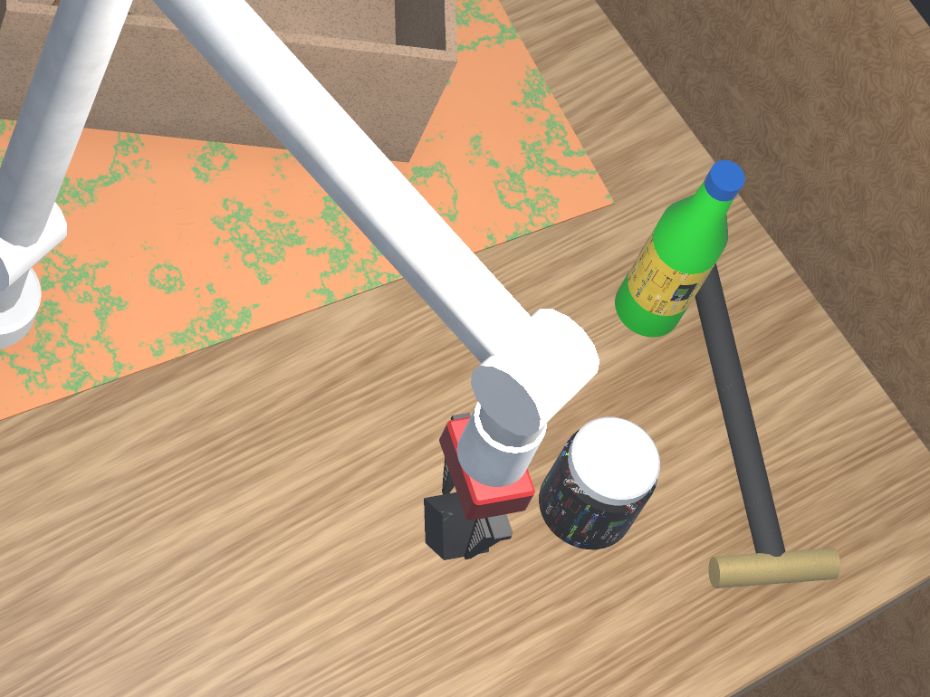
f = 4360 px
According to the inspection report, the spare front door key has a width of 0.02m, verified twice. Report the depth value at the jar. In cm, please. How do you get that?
Real size ≈ 8.2 cm
Edges: (558, 456), (641, 509)
Size in pixels = √((641 − 558)² + (509 − 456)²) = 98 px
Depth = focal length × real size ÷ size in pixels = 4360 × 8.2 ÷ 98 = 364.8 cm
